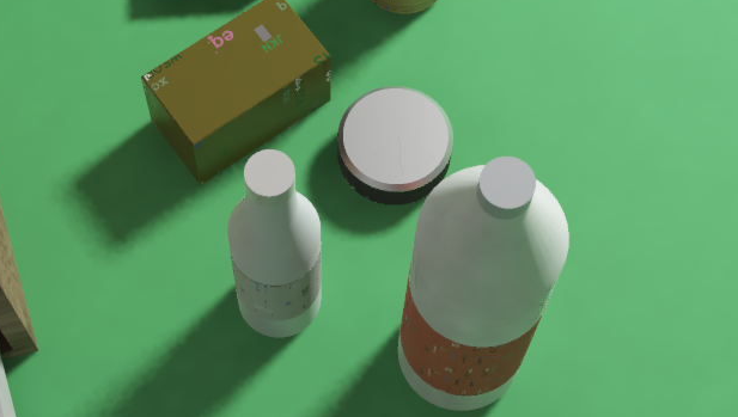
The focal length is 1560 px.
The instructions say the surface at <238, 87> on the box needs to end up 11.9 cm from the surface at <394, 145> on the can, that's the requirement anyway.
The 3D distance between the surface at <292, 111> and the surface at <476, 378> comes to 26 cm.
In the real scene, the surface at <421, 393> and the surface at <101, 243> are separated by 25.9 cm, point to point.
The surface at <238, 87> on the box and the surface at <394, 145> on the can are 12.1 cm apart.
